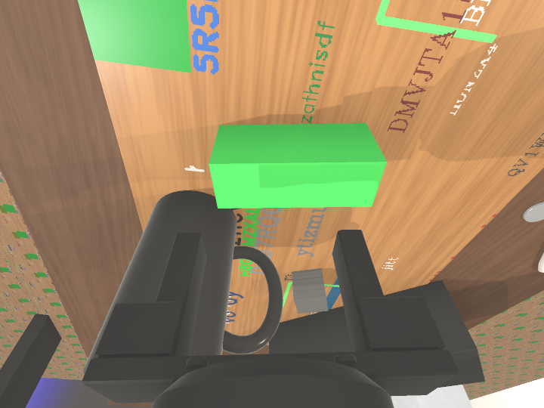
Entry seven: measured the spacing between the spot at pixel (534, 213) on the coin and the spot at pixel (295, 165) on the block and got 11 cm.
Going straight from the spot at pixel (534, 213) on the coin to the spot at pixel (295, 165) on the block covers 11 cm.
